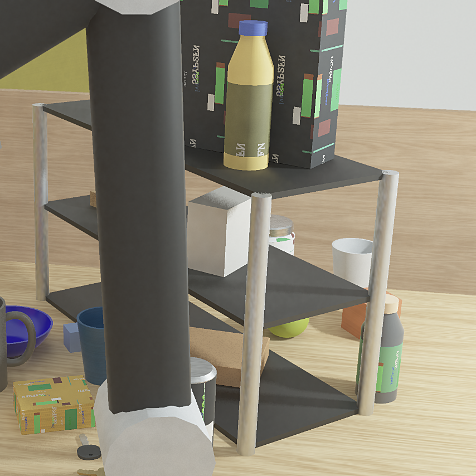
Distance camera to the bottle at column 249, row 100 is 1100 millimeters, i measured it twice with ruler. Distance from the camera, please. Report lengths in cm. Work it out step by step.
Distance from the camera ≈ 110.0 cm (from the question)
So the depth is 110.0 cm.
